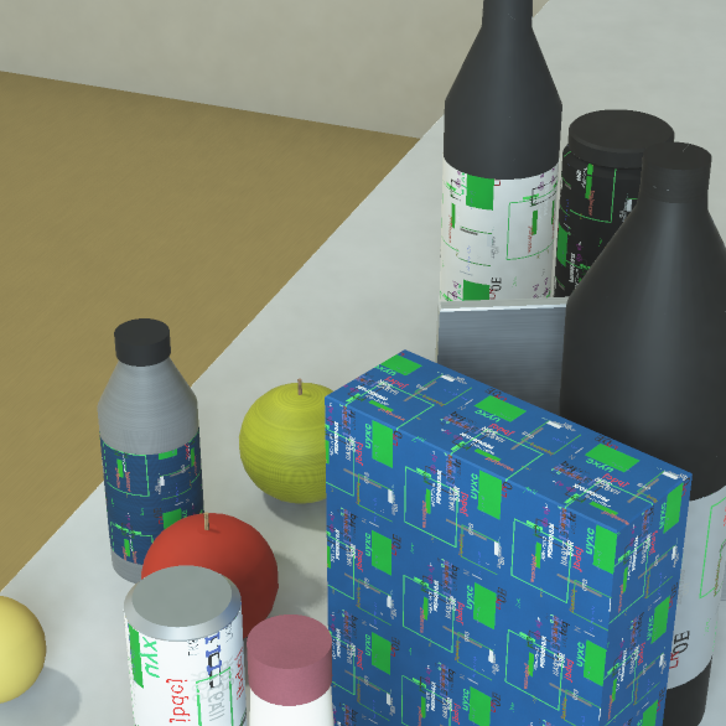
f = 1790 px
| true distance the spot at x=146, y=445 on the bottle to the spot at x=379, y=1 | 257cm |
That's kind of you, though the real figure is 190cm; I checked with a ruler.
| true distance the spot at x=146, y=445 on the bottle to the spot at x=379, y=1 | 190cm |
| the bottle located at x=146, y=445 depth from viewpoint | 72cm |
